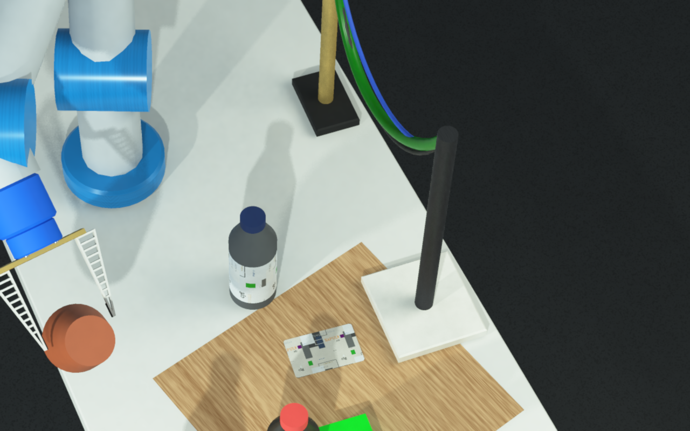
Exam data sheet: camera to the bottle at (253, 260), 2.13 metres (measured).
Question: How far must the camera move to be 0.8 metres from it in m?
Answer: 1.33 metres

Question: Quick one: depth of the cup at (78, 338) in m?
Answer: 1.89 metres

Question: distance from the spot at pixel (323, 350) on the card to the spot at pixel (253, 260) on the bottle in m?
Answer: 0.15 metres

